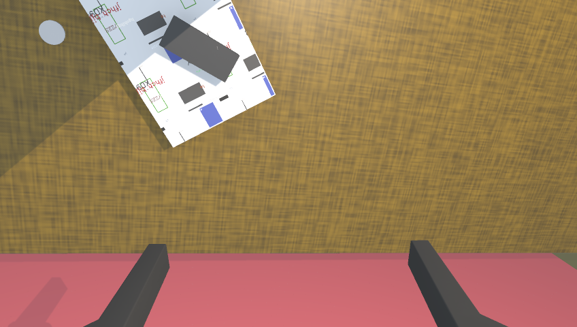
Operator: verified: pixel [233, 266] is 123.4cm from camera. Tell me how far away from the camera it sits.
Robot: Seen from the camera, pixel [233, 266] lies at a depth of 123.4cm.
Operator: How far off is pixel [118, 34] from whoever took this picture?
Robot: The distance between the lens and pixel [118, 34] is 48.7cm.
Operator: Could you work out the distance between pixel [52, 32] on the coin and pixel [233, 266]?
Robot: Pixel [52, 32] on the coin and pixel [233, 266] are 90.2cm apart.
